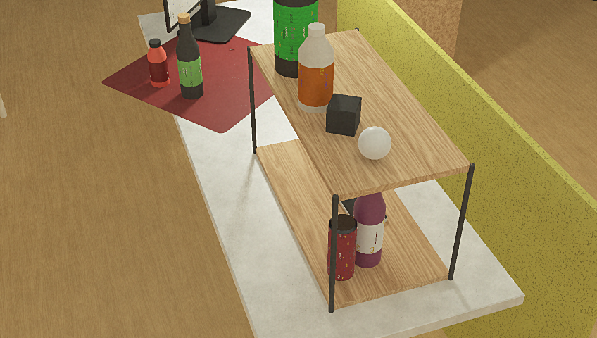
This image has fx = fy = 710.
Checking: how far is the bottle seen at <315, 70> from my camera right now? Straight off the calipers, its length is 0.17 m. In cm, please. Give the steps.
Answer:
Real size = 17.0 cm, as given
Endpoints: (316, 22), (316, 113)
Size in the image = 113 - 22 = 91 px
Distance from the camera = focal length * real size / size in the image = 710 * 17.0 / 91 = 132.6 cm
